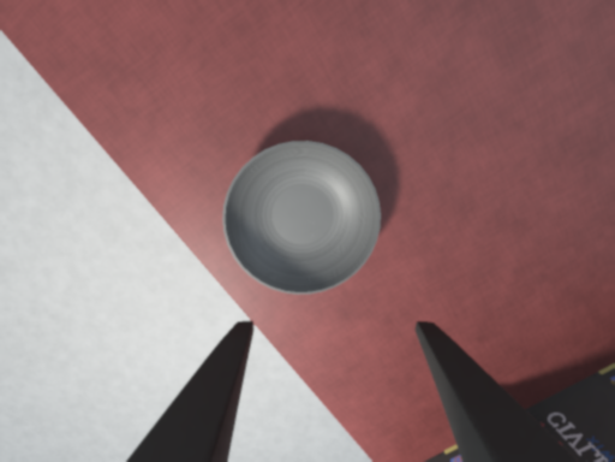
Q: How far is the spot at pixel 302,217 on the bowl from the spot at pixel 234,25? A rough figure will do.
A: Around 23 cm, point to point.
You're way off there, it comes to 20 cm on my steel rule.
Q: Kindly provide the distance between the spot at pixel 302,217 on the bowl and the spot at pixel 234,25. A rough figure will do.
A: Using the given value, 20 cm.
